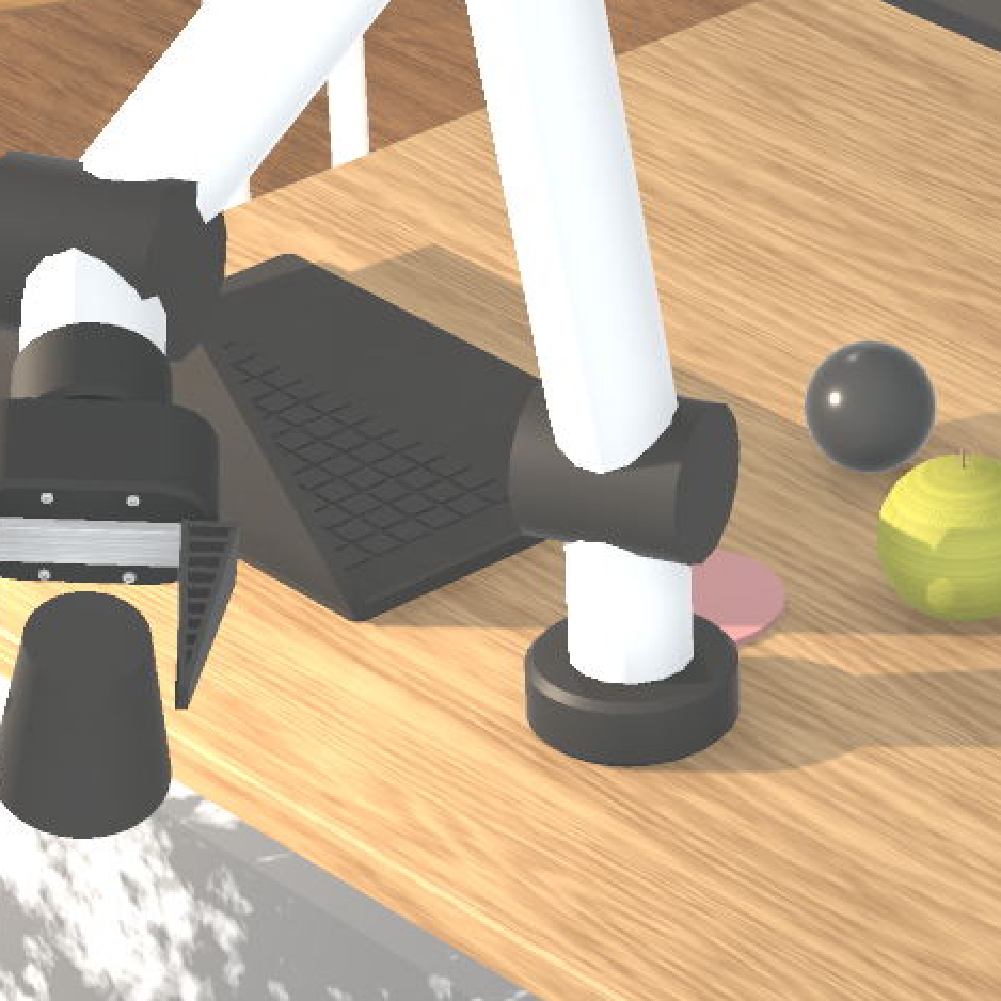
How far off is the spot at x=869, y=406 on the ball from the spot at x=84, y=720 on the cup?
0.83 m
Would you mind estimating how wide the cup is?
0.06 m
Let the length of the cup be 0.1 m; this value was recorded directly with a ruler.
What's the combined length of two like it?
0.2 m
